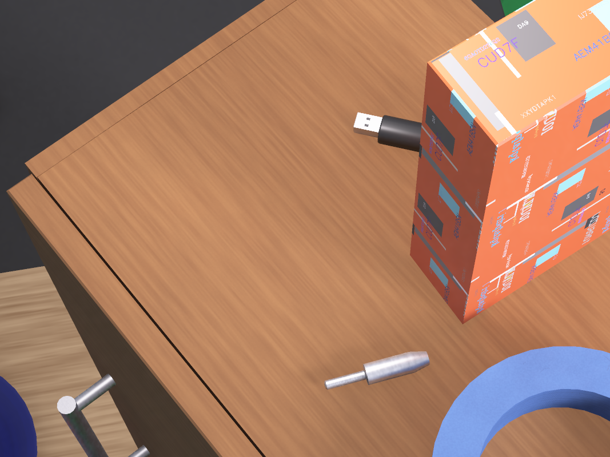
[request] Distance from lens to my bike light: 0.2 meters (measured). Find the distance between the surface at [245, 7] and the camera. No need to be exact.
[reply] 1.31 meters
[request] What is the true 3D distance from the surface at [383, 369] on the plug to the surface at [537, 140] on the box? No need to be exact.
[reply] 0.15 meters
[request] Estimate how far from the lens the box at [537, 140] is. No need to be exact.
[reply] 0.46 meters
